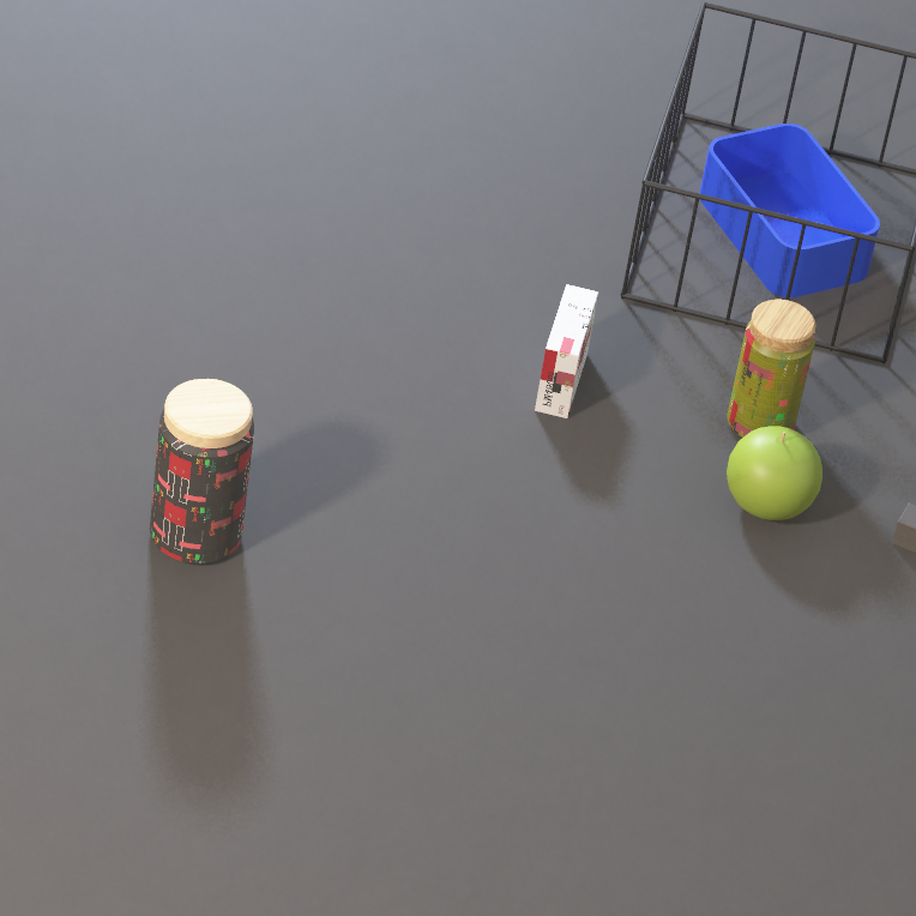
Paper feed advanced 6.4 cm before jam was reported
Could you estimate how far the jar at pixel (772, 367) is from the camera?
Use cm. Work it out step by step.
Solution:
Real size ≈ 11.5 cm
Edges: (760, 427), (787, 302)
Apparent size = √((787 - 760)² + (427 - 302)²) = 128 px
Focal length ≈ 4050 px
Depth = focal length · real size / apparent size = 4050 · 11.5 / 128 = 363.9 cm
